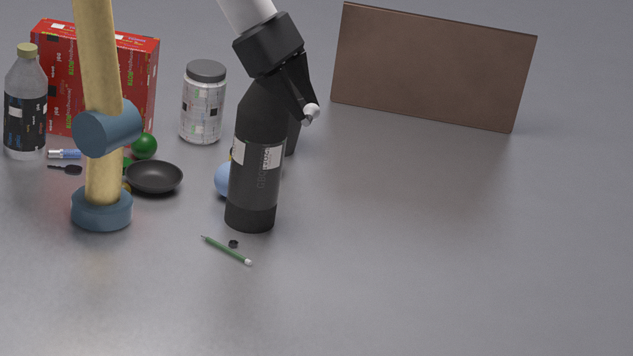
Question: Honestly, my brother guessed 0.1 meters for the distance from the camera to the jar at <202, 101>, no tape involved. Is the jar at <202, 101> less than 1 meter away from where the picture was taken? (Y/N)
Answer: N

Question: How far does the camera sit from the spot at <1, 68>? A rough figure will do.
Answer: 2.2 meters

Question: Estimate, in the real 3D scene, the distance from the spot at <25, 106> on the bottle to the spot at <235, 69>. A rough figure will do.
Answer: 0.5 meters

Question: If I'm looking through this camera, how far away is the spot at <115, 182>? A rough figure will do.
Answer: 1.8 meters

